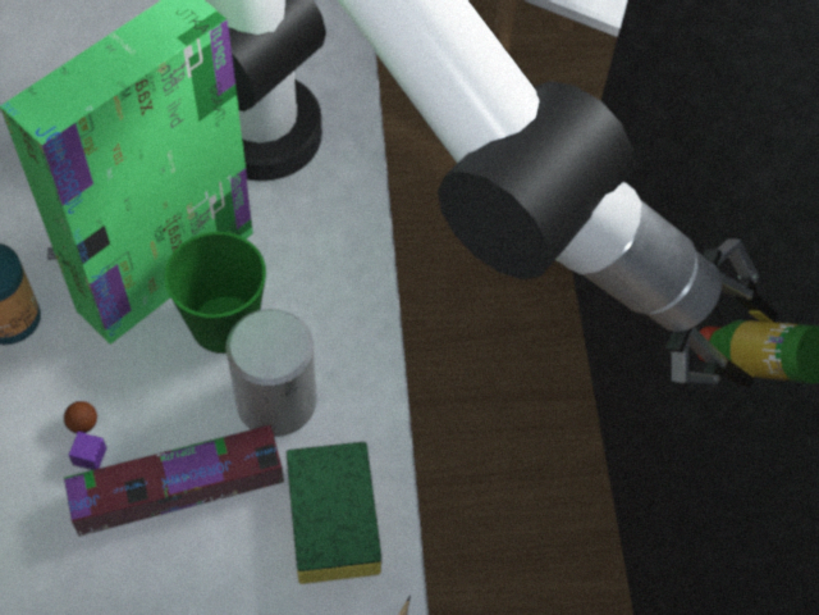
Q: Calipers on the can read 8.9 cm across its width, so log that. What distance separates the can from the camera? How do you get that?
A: True size = 8.9 cm (your figure)
Opposite edges: (230, 375), (313, 370)
Size in pixels = √((313 - 230)² + (375 - 370)²) = 83 px
Focal length ≈ 1240 px
Distance from the camera = focal length · true size / size in pixels = 1240 · 8.9 / 83 = 133.0 cm
